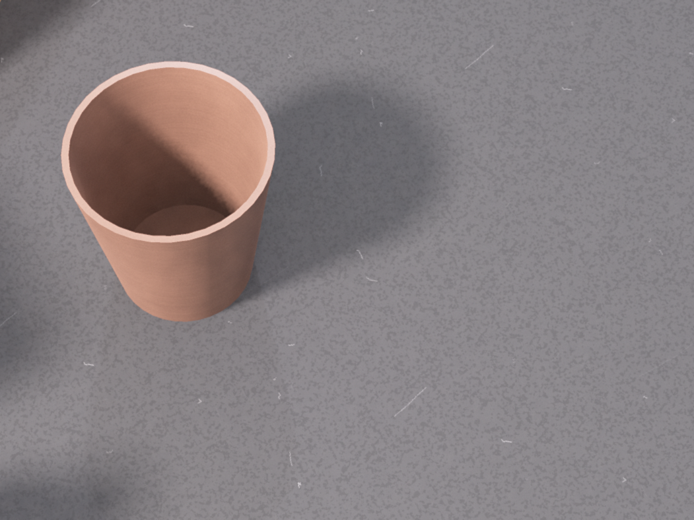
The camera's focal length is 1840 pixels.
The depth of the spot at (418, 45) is 920mm.
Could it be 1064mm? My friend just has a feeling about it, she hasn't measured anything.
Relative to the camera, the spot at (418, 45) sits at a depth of 920mm.
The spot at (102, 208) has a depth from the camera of 823mm.
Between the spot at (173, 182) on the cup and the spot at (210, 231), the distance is 107mm.
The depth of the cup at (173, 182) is 856mm.
